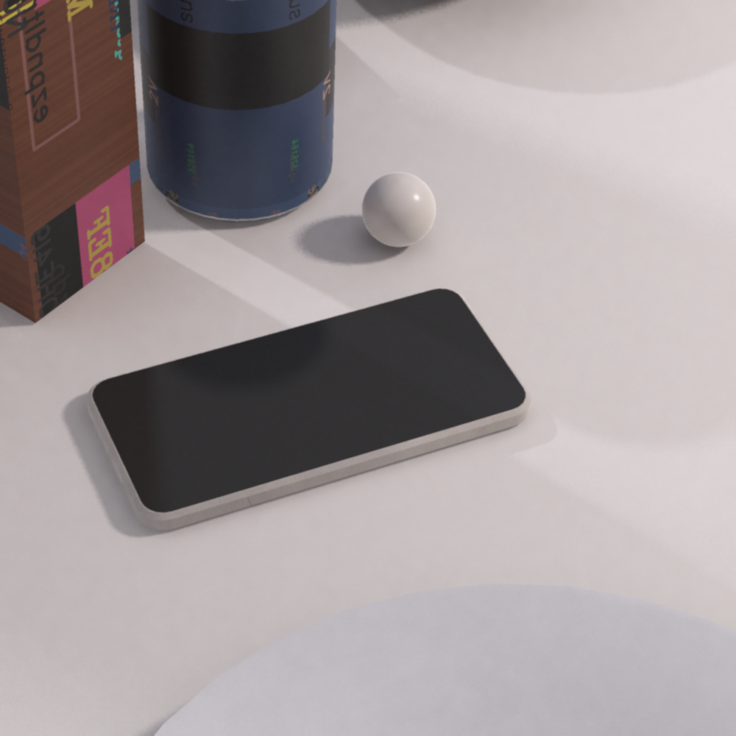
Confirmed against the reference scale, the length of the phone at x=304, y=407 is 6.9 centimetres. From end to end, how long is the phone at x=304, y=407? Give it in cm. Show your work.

Physical size ≈ 6.9 cm (from the question)
There's nothing to calculate: the length is 6.9 cm.
